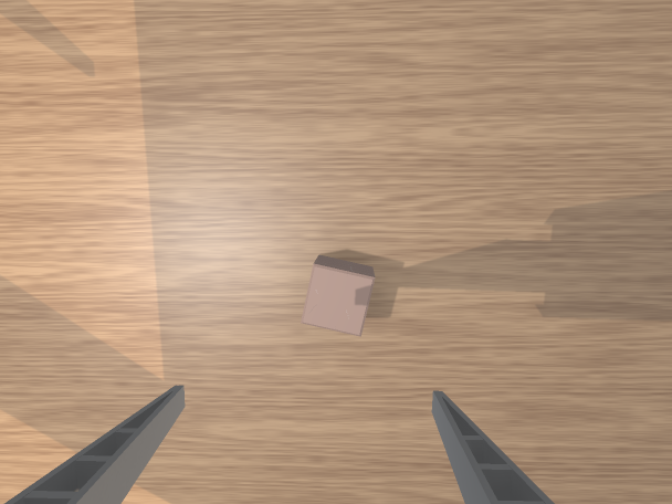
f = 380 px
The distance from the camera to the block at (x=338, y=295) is 23 centimetres.
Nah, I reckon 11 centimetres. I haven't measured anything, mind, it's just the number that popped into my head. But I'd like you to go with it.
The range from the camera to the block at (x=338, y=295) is 23 centimetres.
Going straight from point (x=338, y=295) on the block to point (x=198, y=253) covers 11 centimetres.
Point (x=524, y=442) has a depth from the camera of 28 centimetres.
